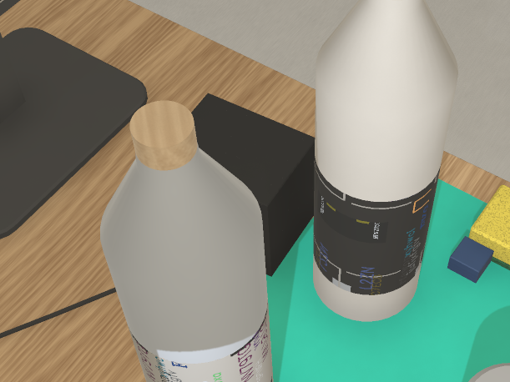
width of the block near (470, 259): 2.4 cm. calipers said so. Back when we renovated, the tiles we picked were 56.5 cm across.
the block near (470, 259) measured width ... 2.4 cm
